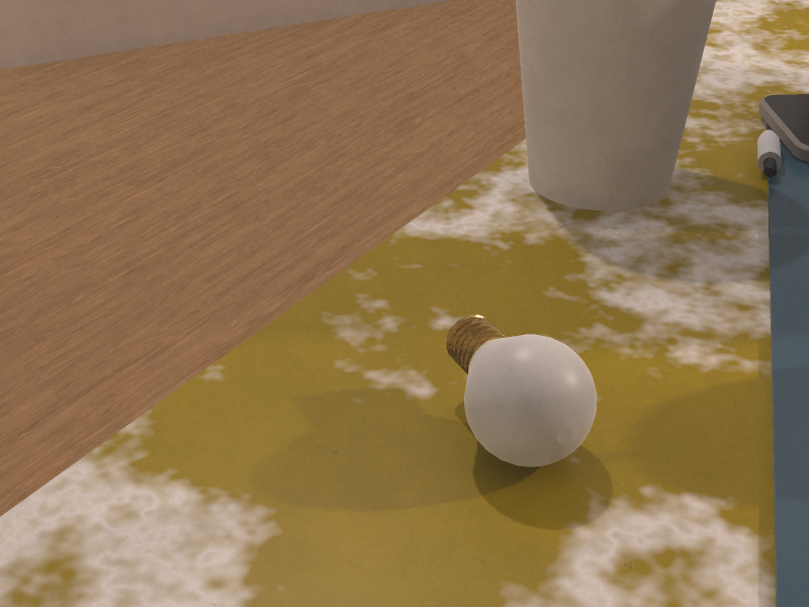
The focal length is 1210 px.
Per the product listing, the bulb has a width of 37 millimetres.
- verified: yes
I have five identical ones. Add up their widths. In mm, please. It works out to 185 millimetres.
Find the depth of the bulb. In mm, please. Depth: 333 millimetres.
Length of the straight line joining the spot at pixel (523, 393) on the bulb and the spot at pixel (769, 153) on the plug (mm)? It comes to 250 millimetres.
